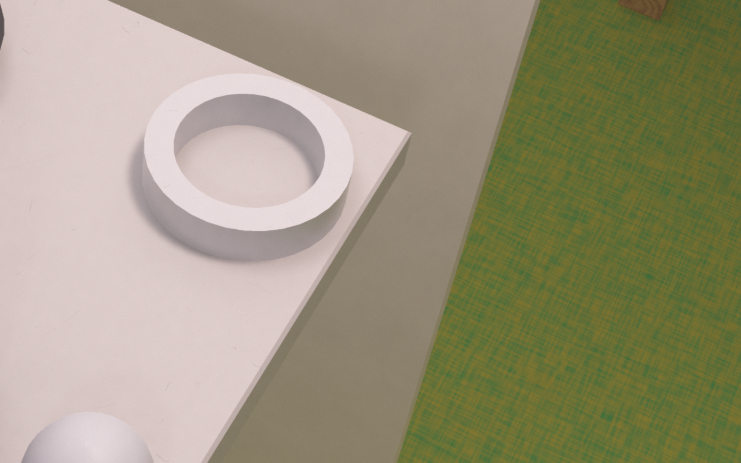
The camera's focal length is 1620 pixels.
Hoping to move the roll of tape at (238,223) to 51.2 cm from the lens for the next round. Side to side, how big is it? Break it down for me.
Distance ≈ 80.3 cm
Edge pixels: (143, 150), (349, 184)
Size in the image = √((349 − 143)² + (184 − 150)²) = 209 px
Physical size = distance × size in the image ÷ focal length = 80.3 × 209 ÷ 1620 = 10.4 cm
